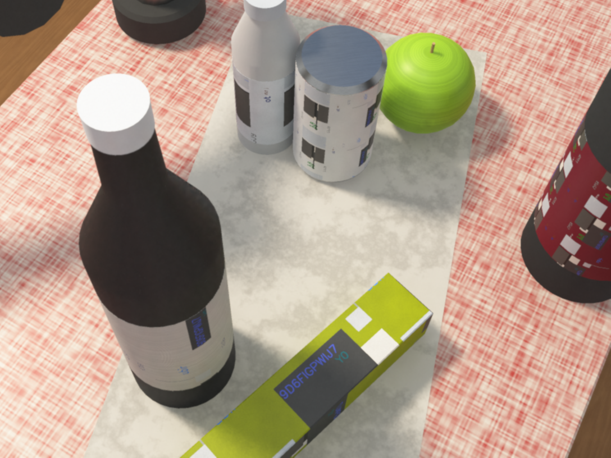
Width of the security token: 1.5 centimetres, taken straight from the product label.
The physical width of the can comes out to 6.3 centimetres.
